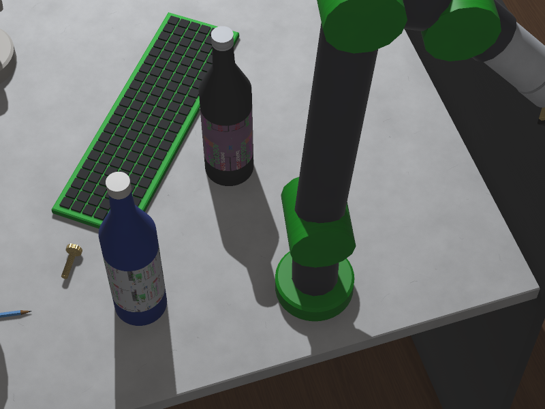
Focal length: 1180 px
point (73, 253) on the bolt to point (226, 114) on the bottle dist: 31 cm
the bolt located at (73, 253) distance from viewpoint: 174 cm
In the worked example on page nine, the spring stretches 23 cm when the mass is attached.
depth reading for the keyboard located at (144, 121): 187 cm
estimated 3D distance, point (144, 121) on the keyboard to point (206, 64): 15 cm
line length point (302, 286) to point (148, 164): 34 cm
